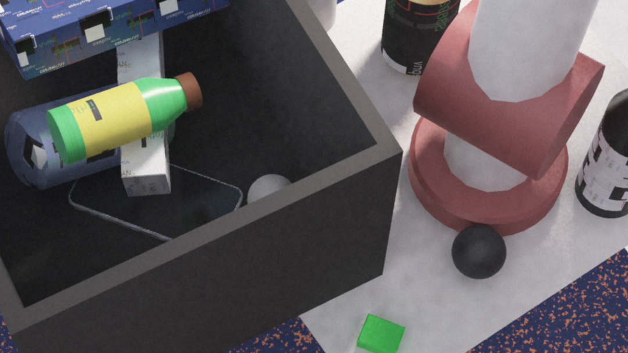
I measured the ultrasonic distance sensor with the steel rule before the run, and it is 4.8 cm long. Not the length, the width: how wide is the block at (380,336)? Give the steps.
Depth: about 105.5 cm
Opposite edges: (362, 329), (400, 344)
Span in the image = sqrt((400 - 362)^2 + (344 - 329)^2) = 41 px
Focal length: about 1270 px
Physical span = depth * span in the image / focal length = 105.5 * 41 / 1270 = 3.4 cm
